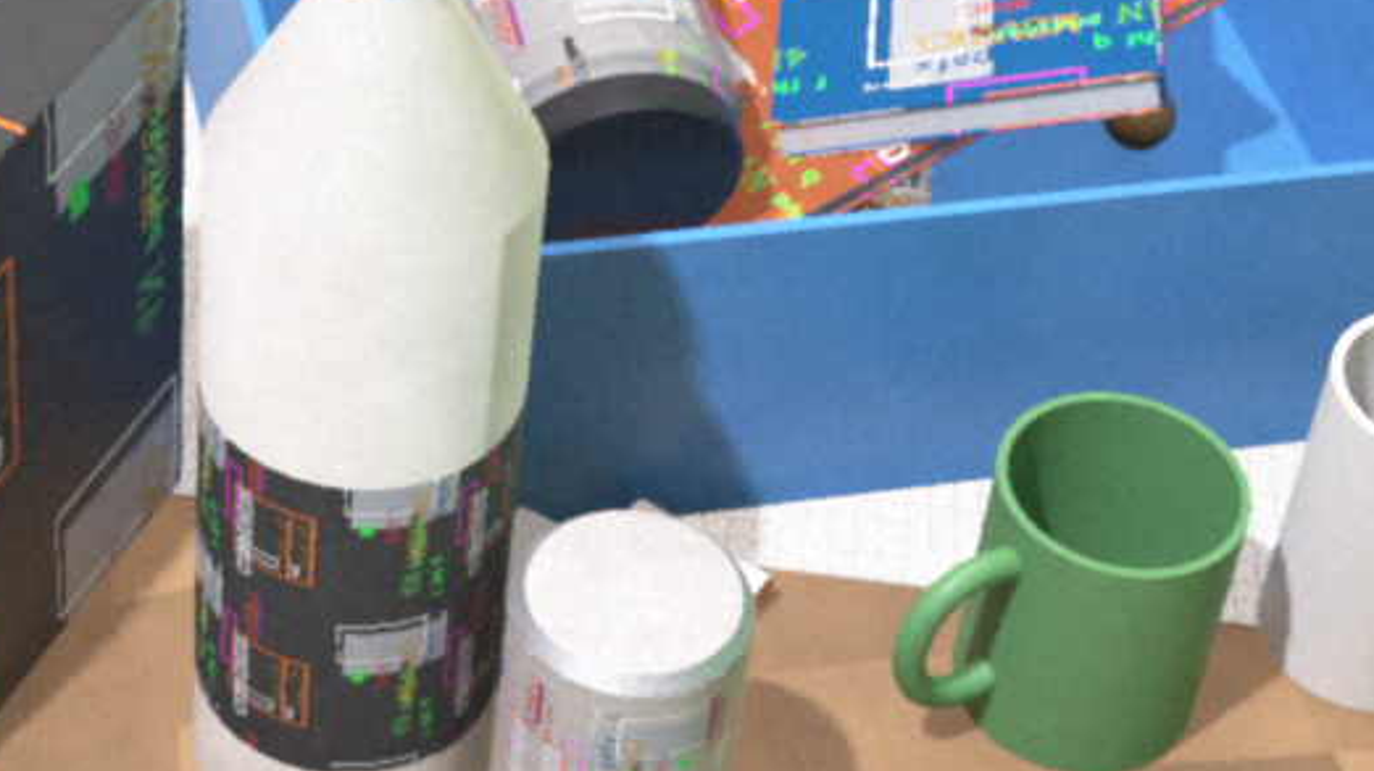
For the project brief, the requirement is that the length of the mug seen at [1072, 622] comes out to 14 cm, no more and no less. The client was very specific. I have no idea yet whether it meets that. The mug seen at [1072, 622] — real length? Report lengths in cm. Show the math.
Distance: about 104.1 cm
Edges: (1007, 747), (1176, 411)
Apparent size = sqrt((1176 - 1007)^2 + (747 - 411)^2) = 376 px
Focal length: about 3490 px
True size = distance * apparent size / focal length = 104.1 * 376 / 3490 = 11.2 cm
